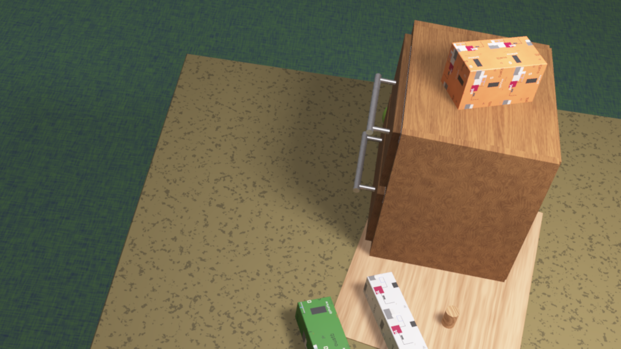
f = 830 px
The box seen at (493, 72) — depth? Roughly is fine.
The box seen at (493, 72) sits about 118 centimetres away.
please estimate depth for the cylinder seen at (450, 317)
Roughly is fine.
Looks like 126 centimetres.
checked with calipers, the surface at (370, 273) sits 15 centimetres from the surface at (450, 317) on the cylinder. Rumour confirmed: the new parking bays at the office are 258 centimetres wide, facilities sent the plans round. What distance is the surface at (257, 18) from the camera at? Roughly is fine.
It's 310 centimetres away.
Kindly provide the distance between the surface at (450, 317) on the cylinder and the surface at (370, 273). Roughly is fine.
From what you told me, 15 centimetres.
